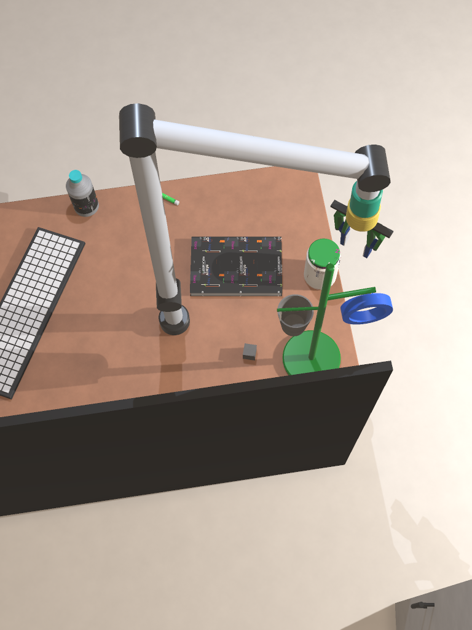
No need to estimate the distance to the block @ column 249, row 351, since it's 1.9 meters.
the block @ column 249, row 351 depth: 1.9 meters.
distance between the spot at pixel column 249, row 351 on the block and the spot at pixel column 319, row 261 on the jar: 0.26 meters.
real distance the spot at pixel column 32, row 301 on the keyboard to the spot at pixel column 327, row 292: 0.79 meters.
